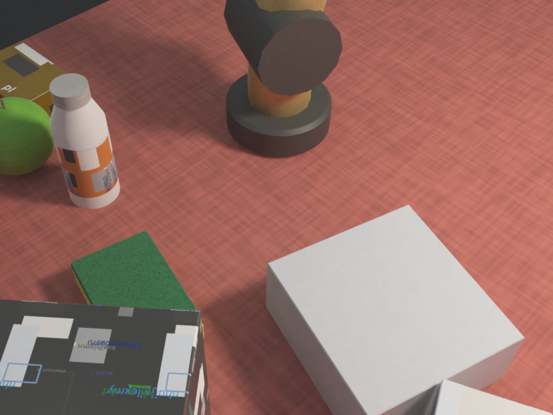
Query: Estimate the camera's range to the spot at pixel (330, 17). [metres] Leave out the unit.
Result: 0.841
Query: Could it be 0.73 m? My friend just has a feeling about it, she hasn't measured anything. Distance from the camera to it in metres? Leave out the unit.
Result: 0.841
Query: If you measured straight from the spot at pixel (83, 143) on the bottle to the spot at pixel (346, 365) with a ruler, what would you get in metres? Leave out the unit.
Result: 0.279
